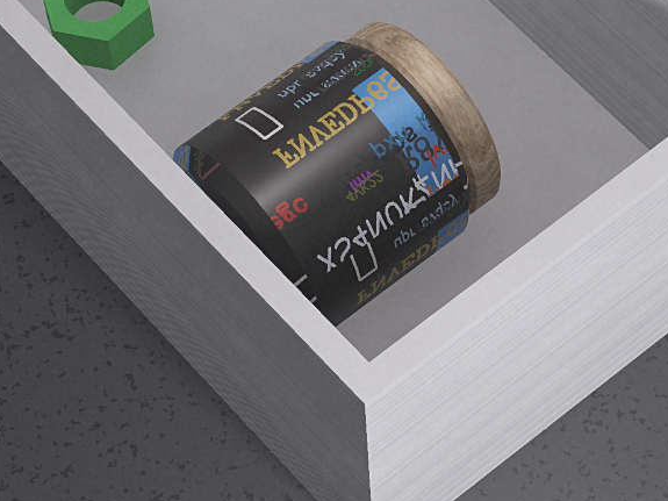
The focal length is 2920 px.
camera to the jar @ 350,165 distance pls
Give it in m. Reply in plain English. The camera sees the jar @ 350,165 at a depth of 1.018 metres.
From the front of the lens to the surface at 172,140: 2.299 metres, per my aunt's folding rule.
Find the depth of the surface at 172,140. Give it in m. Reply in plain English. The distance between the lens and the surface at 172,140 is 2.299 metres.
